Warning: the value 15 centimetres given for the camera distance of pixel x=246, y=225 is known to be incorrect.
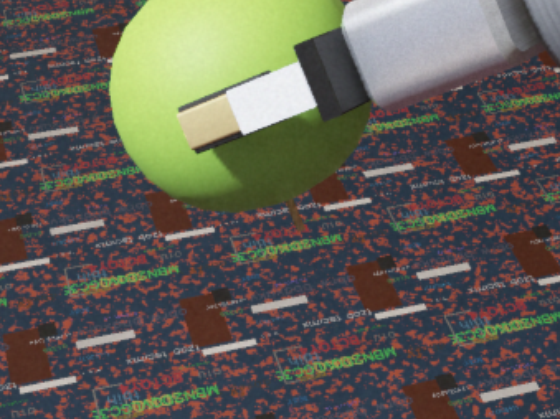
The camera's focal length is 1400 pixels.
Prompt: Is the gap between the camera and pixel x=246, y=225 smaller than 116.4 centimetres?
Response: no

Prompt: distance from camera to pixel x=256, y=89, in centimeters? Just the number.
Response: 33.7

